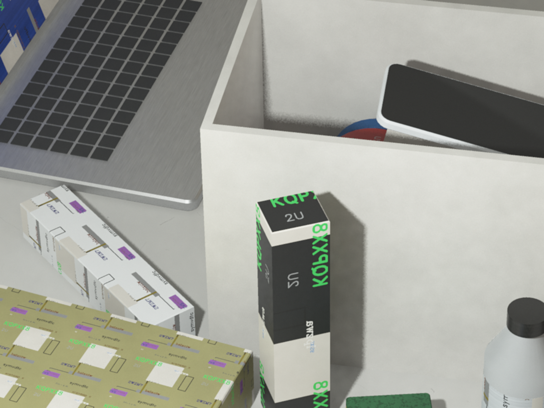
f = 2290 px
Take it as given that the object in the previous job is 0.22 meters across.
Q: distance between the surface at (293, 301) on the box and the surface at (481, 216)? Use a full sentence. Measured in 3D, the distance from the surface at (293, 301) on the box to the surface at (481, 216) is 0.15 meters.
